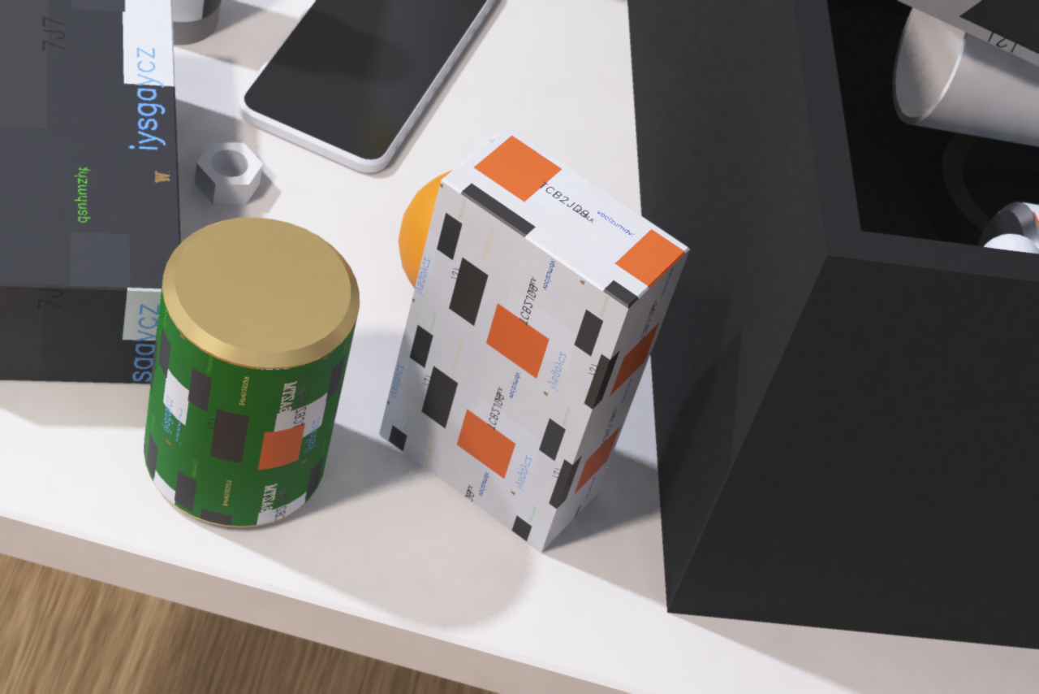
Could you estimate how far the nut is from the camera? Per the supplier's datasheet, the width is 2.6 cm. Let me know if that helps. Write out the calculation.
Physical size ≈ 2.6 cm (from the question)
Endpoints: (195, 172), (261, 175)
Size in pixels = √((261 - 195)² + (175 - 172)²) = 66 px
Focal length ≈ 2260 px
Depth = focal length × physical size / size in pixels = 2260 × 2.6 / 66 = 89.0 cm
